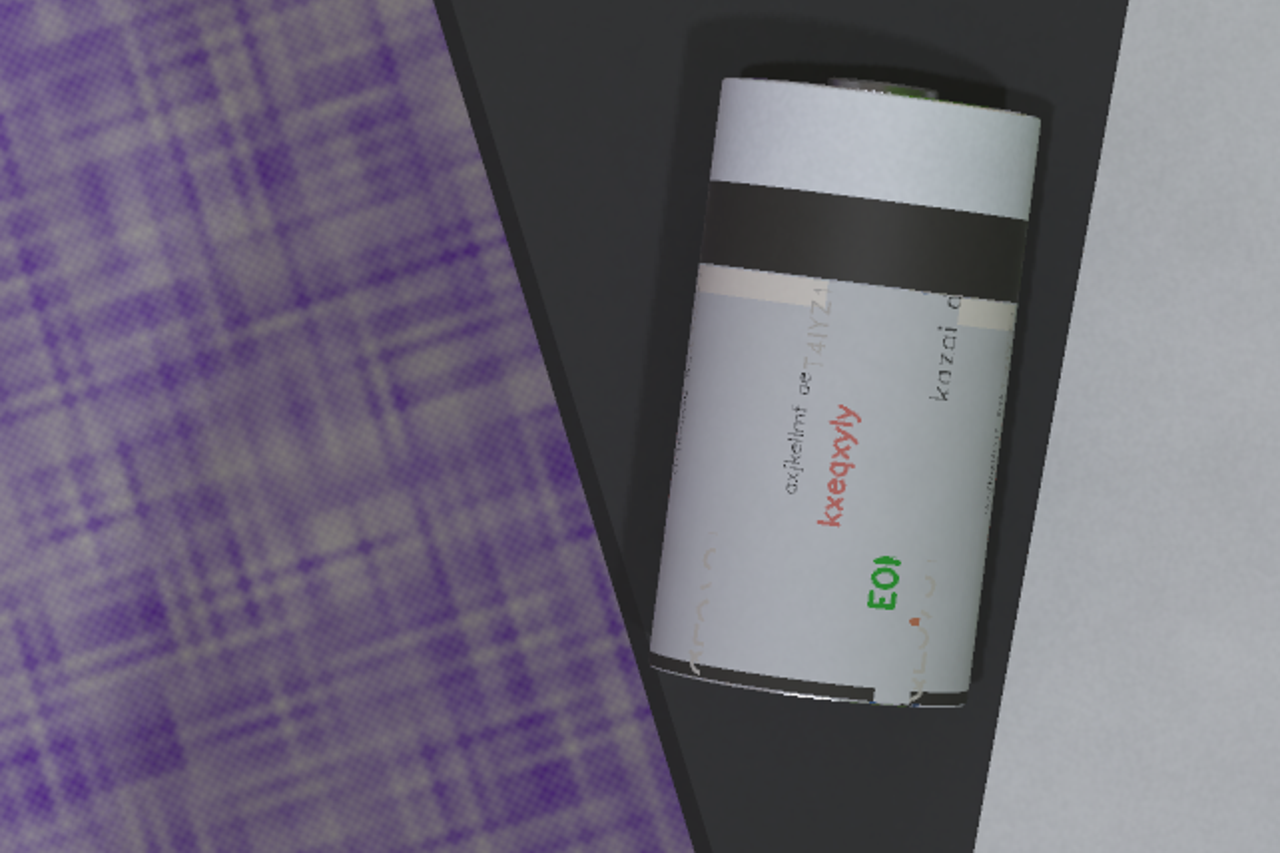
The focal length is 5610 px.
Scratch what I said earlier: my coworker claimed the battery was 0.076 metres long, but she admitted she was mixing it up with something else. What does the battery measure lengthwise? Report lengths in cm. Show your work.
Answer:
Distance ≈ 55.9 cm
Edge pixels: (805, 696), (884, 81)
Span in the image = sqrt((884 - 805)^2 + (696 - 81)^2) = 620 px
True span = distance * span in the image / focal length = 55.9 * 620 / 5610 = 6.2 cm
